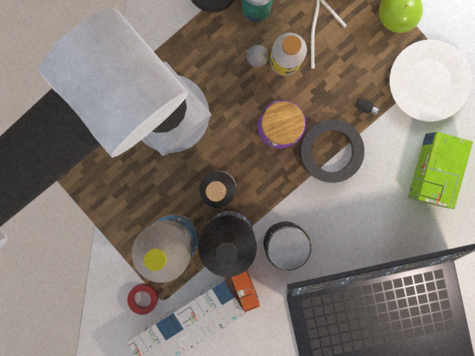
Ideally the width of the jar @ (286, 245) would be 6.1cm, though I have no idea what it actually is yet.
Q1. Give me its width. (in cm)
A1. 8.6

